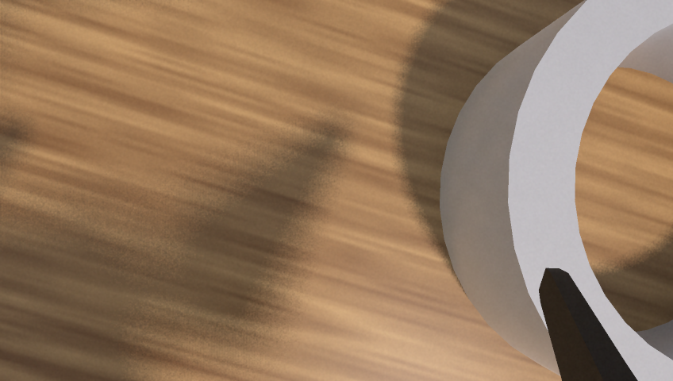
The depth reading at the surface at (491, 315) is 15 cm.
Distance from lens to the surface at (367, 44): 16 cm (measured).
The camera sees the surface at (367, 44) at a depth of 16 cm.
